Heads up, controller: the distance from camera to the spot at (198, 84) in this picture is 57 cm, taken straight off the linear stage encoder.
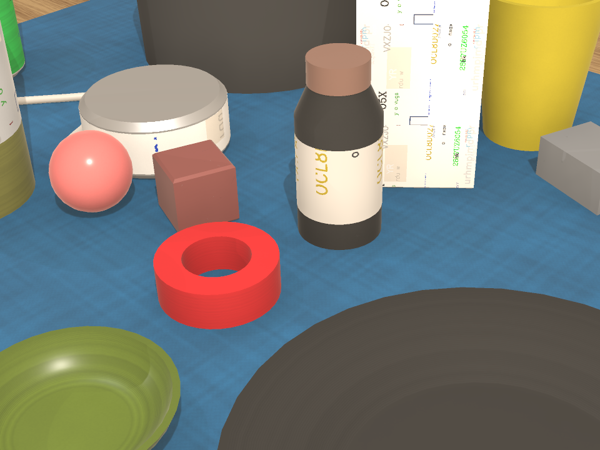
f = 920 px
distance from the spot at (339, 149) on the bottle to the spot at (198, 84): 16 cm.
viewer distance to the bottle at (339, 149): 45 cm.
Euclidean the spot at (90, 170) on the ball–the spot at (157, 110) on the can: 7 cm.
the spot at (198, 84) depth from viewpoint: 57 cm.
